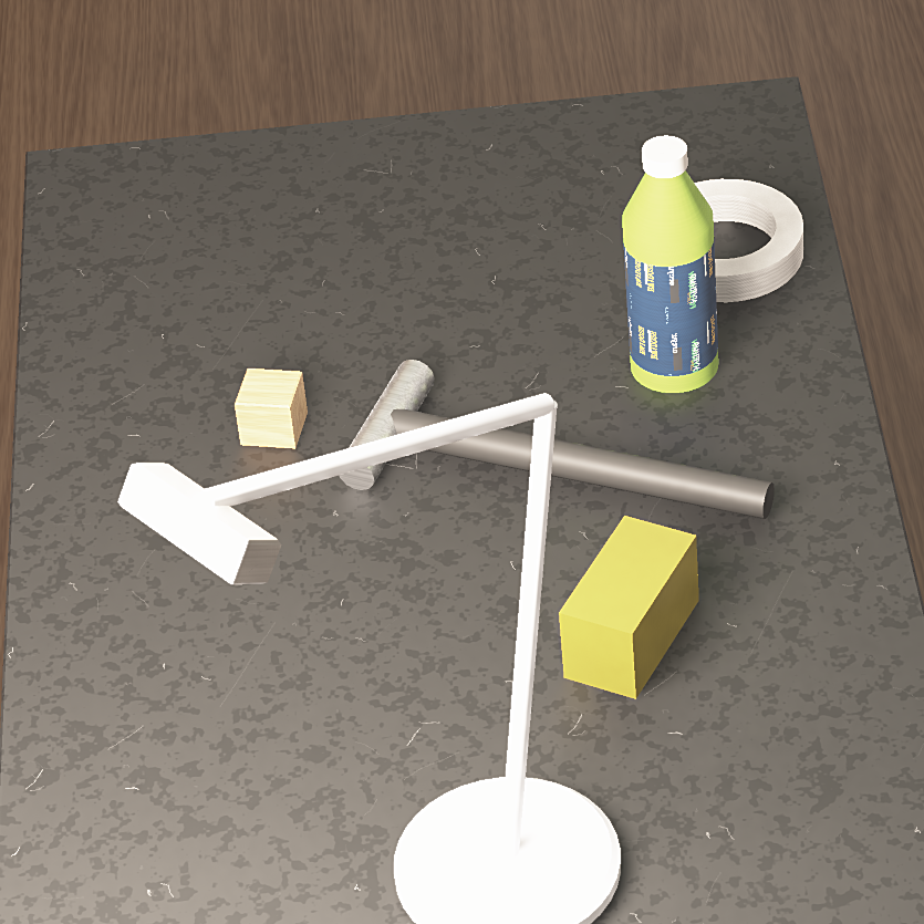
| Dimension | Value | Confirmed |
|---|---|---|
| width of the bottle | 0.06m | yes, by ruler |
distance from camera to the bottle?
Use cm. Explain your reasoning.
Physical span = 6.0 cm, as given
Endpoints: (625, 266), (713, 262)
Span in the image = √((713 - 625)² + (266 - 262)²) = 88 px
Focal length ≈ 3580 px
Distance from the camera = focal length × physical span / span in the image = 3580 × 6.0 / 88 = 244.1 cm
